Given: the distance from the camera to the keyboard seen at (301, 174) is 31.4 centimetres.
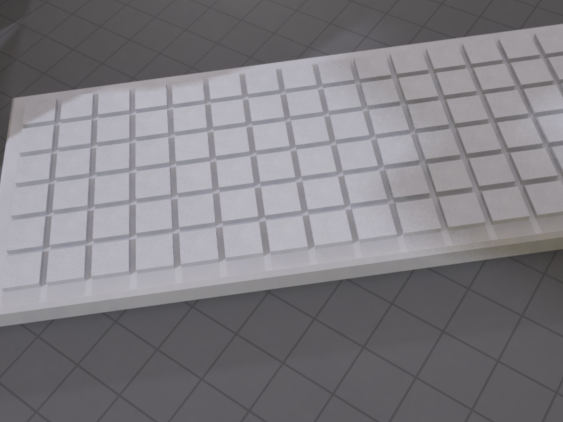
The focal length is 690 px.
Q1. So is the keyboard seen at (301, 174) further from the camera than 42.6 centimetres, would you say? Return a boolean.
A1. false

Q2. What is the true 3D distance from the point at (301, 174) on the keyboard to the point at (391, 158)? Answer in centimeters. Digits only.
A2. 4.2

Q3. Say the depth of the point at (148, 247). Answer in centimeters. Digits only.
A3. 29.5

